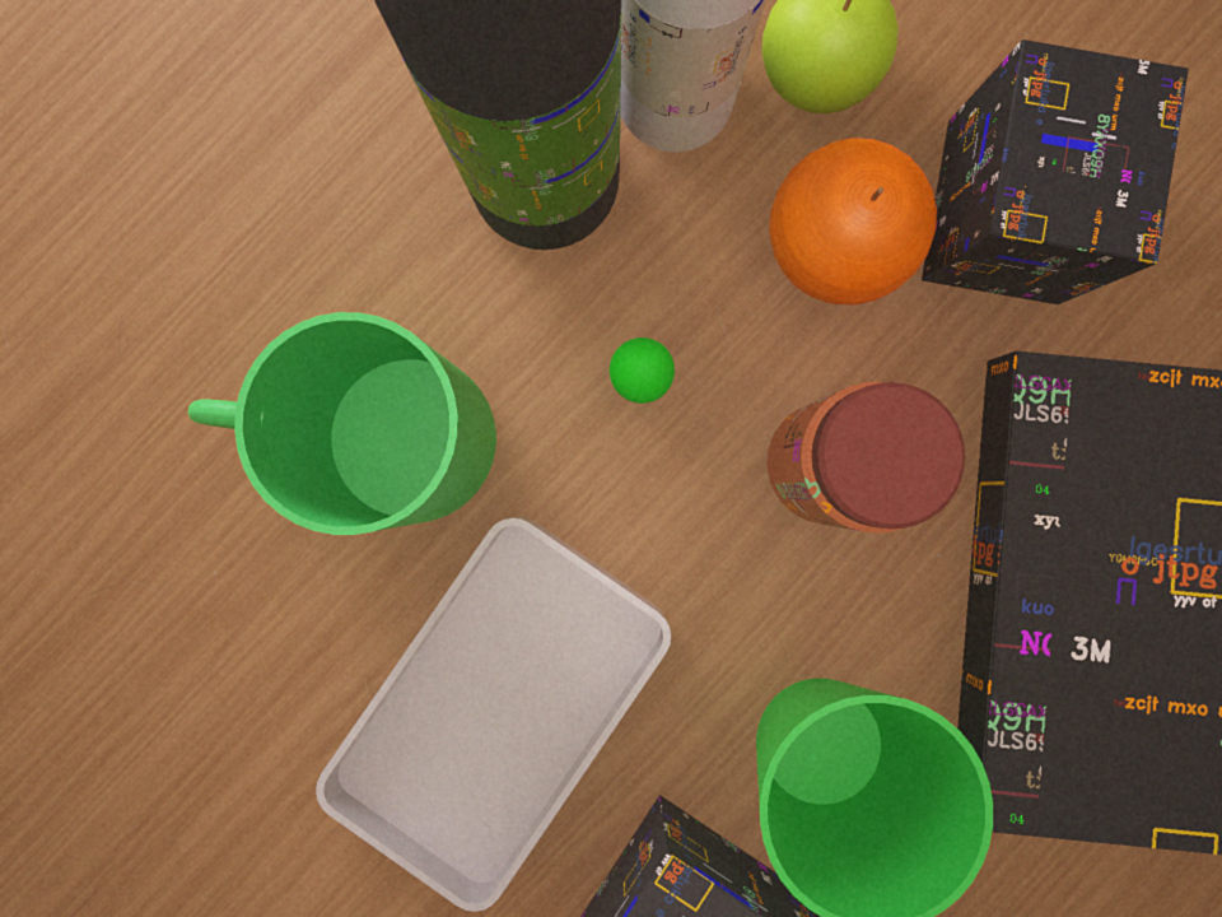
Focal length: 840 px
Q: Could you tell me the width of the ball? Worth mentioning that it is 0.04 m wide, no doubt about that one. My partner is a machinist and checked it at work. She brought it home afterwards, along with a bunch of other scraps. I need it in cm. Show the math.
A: True size ~ 4.0 cm, as given
Answer: 4.0 cm
